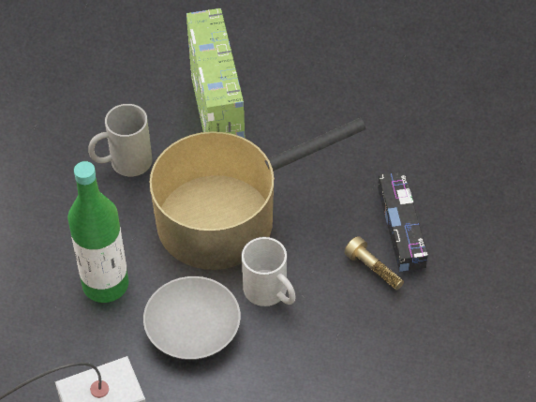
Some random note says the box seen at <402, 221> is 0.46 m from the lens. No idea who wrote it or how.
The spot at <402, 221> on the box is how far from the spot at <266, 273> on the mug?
0.27 m
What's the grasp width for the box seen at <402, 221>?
0.05 m
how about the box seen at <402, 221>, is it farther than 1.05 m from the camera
yes
